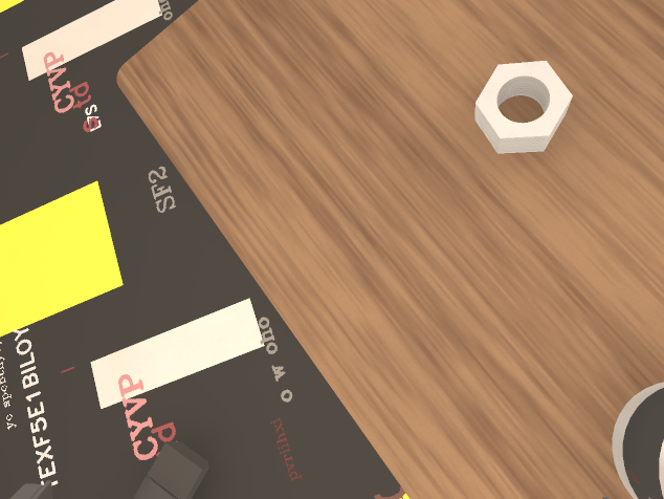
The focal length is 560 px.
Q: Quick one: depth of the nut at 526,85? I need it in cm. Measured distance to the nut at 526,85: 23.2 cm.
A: 23.2 cm
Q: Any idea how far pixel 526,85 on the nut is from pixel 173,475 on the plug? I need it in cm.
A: approx. 21.7 cm
